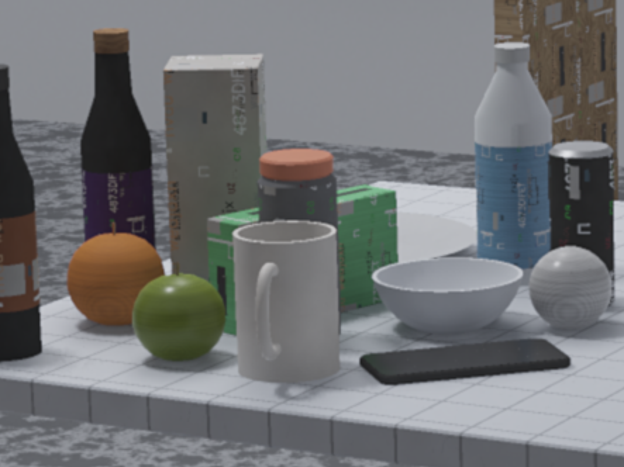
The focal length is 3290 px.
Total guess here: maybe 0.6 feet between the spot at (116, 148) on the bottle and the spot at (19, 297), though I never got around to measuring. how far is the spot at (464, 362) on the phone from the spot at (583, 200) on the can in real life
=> about 0.8 feet
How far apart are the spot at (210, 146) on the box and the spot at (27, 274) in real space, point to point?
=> about 0.7 feet
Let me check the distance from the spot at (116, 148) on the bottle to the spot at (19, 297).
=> about 0.7 feet
